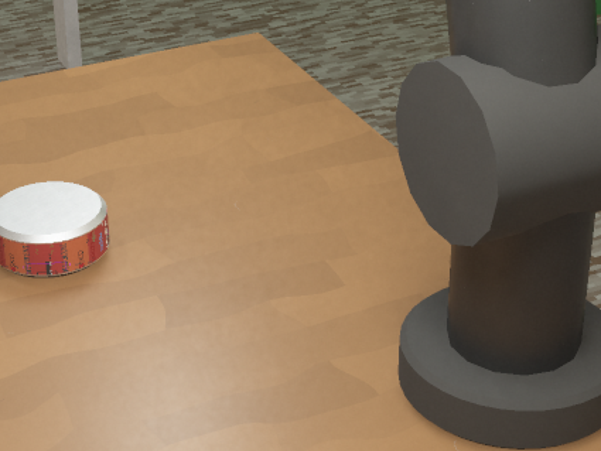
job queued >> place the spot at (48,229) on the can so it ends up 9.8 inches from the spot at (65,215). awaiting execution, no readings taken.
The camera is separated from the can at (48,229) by 39.9 inches.
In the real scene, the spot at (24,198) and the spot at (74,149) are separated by 5.9 inches, point to point.
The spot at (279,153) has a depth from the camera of 46.8 inches.
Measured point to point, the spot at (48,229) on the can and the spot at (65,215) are 0.9 inches apart.
